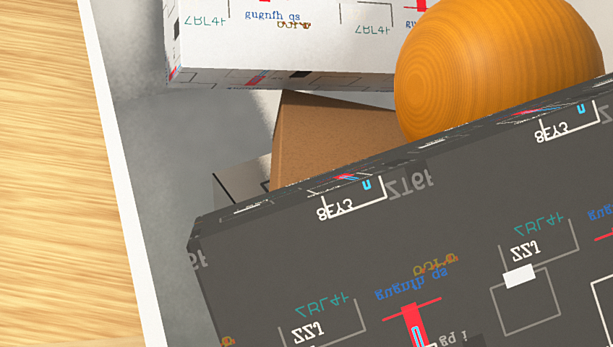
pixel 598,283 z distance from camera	17 centimeters.
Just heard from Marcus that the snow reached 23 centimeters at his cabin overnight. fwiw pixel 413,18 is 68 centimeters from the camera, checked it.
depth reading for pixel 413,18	68 centimeters.
